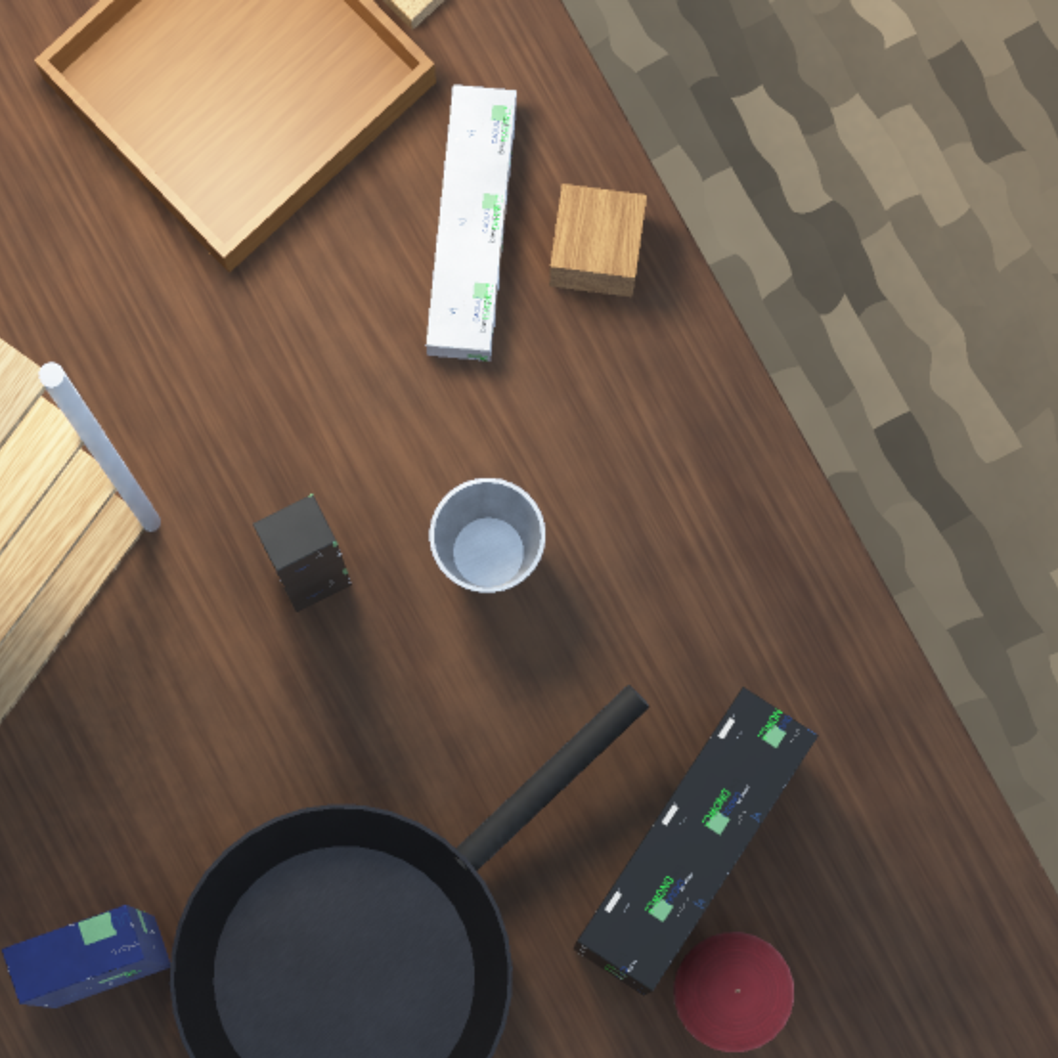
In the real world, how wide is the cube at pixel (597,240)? Approximately 0.06 m.
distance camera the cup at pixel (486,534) Approximately 2.41 m.
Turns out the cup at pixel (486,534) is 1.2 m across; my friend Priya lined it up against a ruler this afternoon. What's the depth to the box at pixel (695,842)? Approximately 2.22 m.
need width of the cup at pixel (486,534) 1.2 m can't be right. It looks like about 0.08 m.
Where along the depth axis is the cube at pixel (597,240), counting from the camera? Approximately 2.38 m.
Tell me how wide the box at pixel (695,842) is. Approximately 0.06 m.
